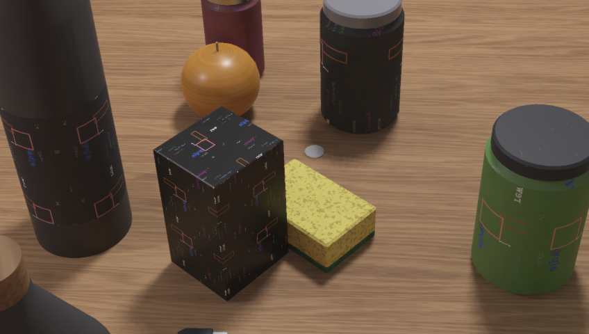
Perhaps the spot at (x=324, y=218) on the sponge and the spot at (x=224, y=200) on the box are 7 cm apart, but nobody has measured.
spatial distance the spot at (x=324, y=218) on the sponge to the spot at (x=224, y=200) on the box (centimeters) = 12
